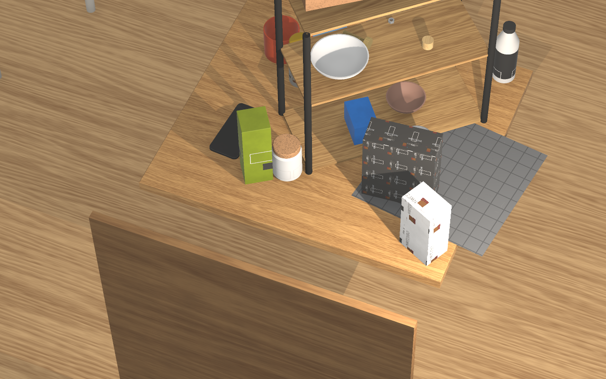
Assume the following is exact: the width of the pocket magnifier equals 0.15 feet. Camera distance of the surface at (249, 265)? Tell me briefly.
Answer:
The depth of the surface at (249, 265) is 12 feet.
